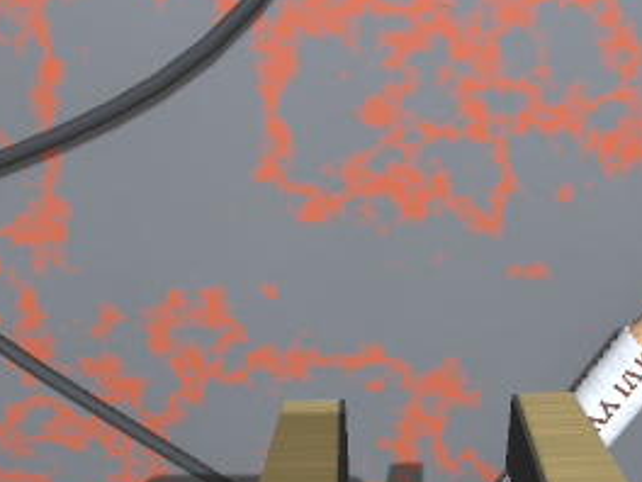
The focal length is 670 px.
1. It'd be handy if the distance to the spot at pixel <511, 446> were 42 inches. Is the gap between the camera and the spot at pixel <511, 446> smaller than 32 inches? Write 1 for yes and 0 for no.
1
